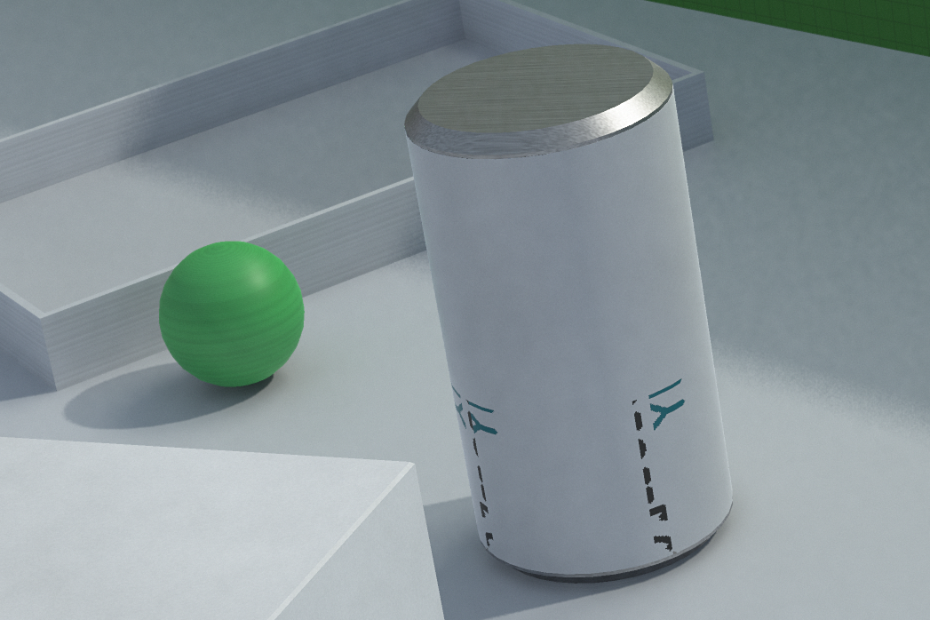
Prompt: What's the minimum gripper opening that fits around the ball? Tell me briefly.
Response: About 1.6 in across.

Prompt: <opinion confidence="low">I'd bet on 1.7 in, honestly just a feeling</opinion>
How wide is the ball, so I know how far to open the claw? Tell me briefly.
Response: 1.6 in, roughly.

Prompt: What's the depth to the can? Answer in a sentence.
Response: I'd estimate 30.4 in.

